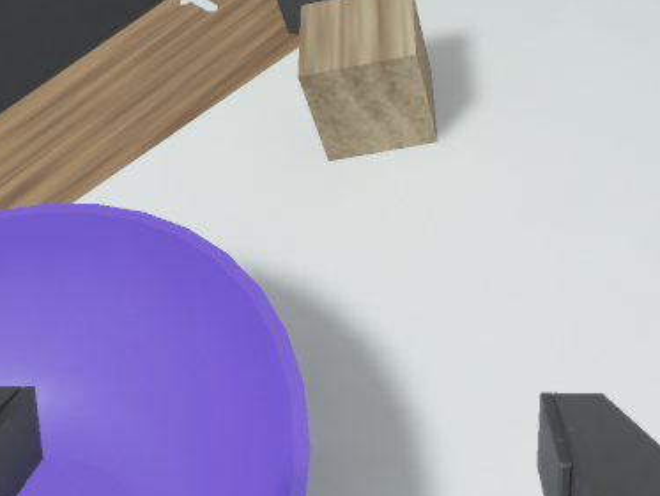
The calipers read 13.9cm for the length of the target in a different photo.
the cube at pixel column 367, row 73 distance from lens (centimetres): 27.7
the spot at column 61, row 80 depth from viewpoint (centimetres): 36.9
